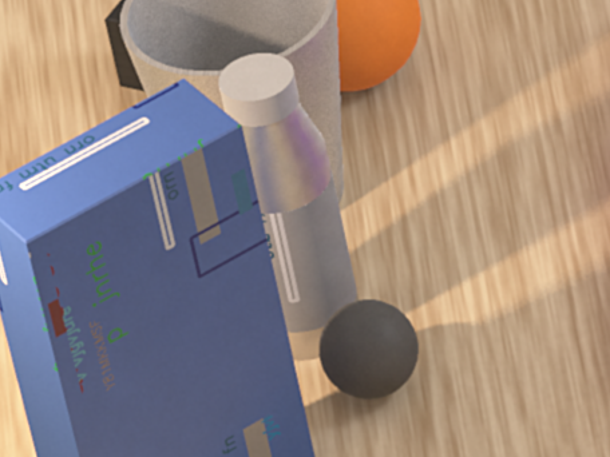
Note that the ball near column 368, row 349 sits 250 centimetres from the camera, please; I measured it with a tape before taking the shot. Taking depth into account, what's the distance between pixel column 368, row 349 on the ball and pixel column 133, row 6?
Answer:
17 centimetres.
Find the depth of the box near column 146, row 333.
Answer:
242 centimetres.
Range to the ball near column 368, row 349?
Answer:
250 centimetres.
